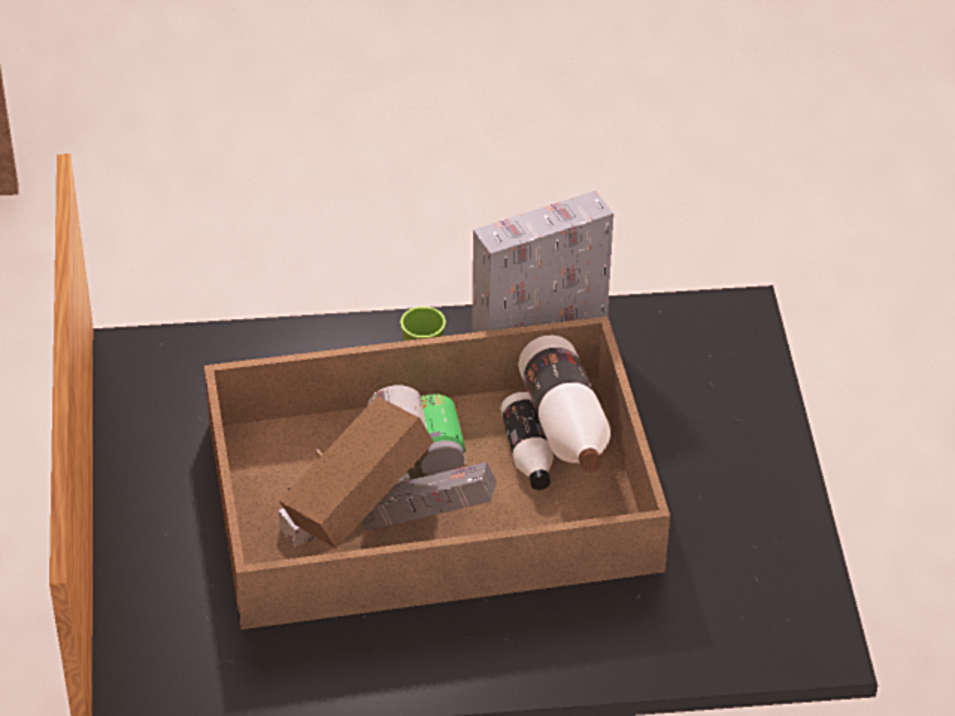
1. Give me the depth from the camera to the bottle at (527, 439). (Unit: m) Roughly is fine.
3.8 m
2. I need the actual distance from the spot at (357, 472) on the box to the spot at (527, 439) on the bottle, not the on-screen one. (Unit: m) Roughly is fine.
0.3 m
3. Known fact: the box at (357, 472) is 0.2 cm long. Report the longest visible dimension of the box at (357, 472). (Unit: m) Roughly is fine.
About 0.2 m, going by the photo. Is 0.2 cm a typo?
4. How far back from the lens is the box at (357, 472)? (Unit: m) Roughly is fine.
3.6 m
